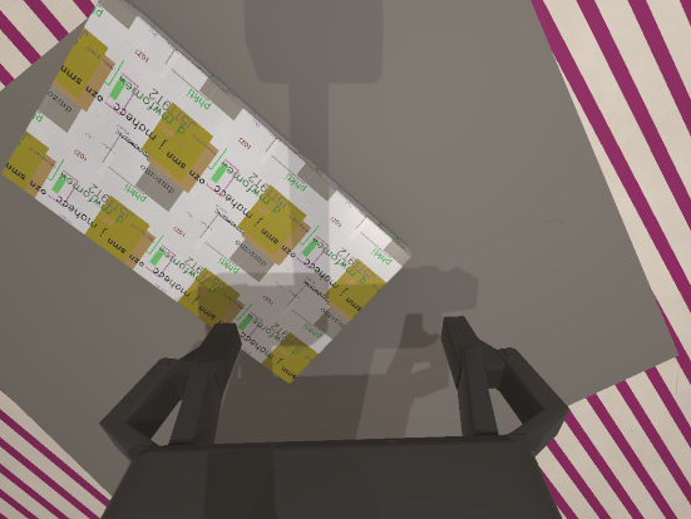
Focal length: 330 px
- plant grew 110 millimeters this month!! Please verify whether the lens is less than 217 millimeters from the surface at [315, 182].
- Yes
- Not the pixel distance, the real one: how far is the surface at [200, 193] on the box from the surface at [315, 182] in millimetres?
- 61 millimeters
